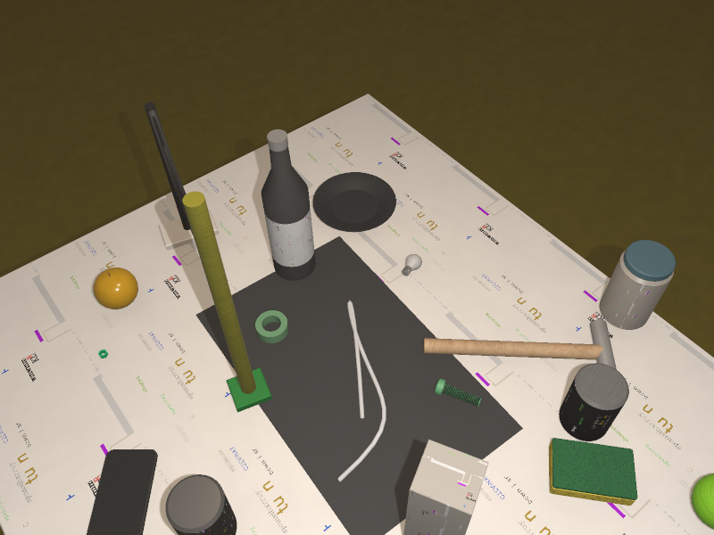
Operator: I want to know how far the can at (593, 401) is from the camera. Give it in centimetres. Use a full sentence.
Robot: Relative to the camera, the can at (593, 401) sits at a depth of 92 cm.
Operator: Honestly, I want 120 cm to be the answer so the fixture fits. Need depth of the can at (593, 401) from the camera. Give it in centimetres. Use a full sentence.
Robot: The can at (593, 401) has a depth from the camera of 92 cm.
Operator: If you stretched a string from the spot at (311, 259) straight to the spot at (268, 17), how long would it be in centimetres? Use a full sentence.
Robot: Between the spot at (311, 259) and the spot at (268, 17), the distance is 264 cm.
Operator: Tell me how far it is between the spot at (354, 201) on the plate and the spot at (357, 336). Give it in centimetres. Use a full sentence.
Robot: The direct distance between the spot at (354, 201) on the plate and the spot at (357, 336) works out to 31 cm.
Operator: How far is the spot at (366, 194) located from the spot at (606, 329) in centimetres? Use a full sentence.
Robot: The Euclidean distance from the spot at (366, 194) to the spot at (606, 329) measures 51 cm.
